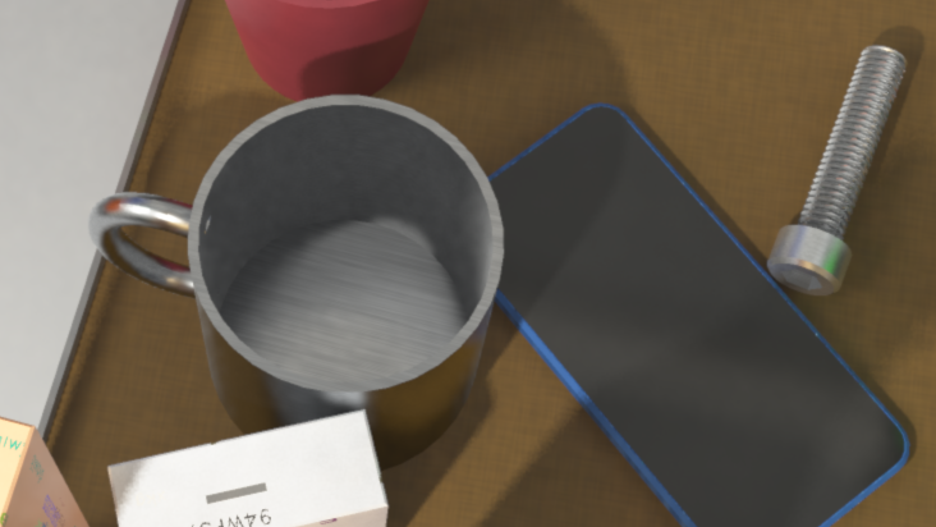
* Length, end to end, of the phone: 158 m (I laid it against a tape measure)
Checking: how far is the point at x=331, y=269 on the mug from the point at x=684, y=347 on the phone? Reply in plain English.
Looks like 119 mm.
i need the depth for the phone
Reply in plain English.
664 mm.
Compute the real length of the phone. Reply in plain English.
Roughly 158 mm. The 158 m figure must have the wrong number or unit.
